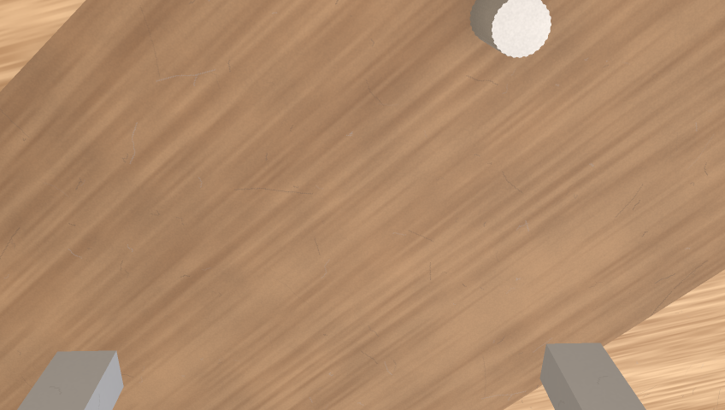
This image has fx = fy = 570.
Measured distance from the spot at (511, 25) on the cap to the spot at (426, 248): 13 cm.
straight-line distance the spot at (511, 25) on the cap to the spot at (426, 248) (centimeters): 13
